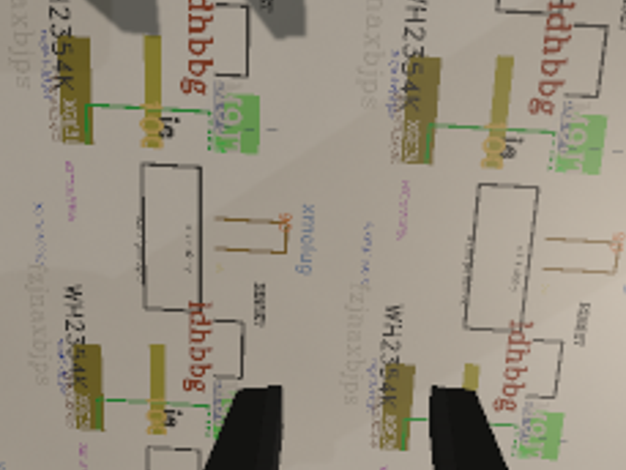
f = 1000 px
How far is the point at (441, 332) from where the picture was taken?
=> 19.5 cm
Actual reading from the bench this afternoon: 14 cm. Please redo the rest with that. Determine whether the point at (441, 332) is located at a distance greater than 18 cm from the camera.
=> No
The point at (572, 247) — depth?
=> 13.3 cm
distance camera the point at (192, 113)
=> 12.9 cm
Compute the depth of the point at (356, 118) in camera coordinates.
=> 12.8 cm
